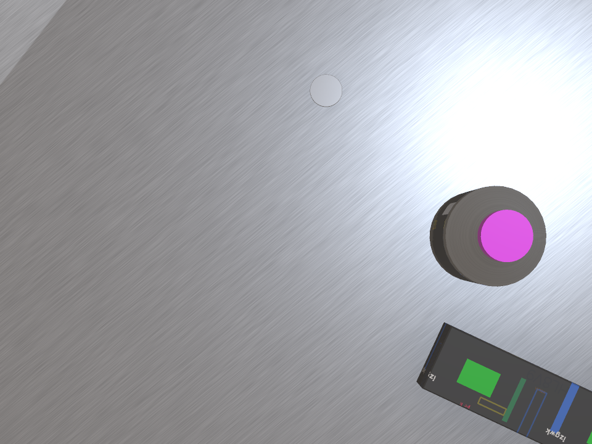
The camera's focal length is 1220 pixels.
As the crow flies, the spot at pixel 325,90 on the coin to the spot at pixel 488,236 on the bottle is 7.2 inches.
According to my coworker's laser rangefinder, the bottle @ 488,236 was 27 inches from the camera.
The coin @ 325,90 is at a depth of 31.9 inches.
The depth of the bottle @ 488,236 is 27 inches.
